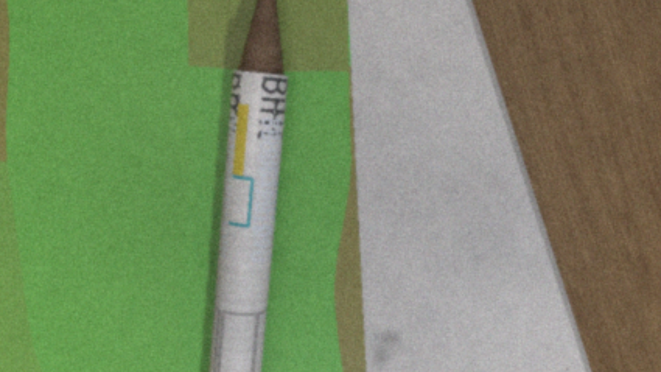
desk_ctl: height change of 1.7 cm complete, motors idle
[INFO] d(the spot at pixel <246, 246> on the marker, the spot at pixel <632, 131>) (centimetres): 76.3
